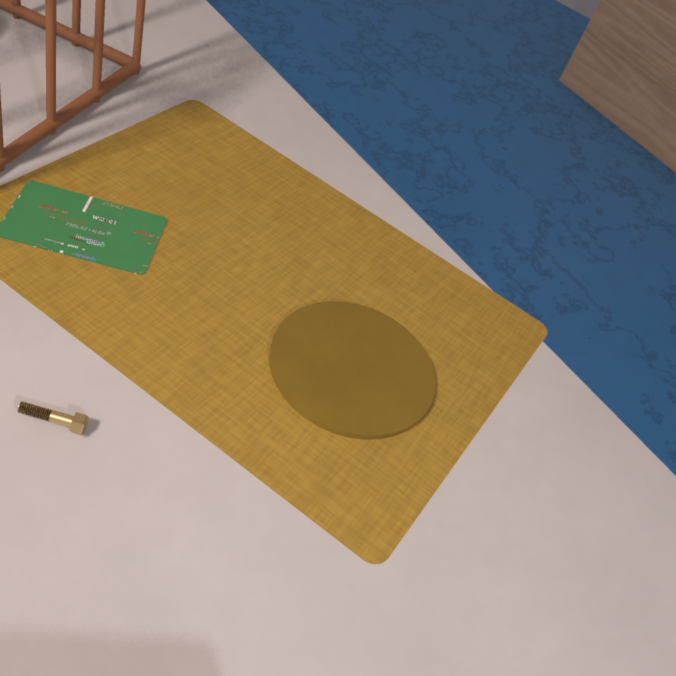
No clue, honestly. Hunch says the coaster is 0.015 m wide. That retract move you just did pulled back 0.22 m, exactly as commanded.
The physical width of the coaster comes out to 0.096 m.
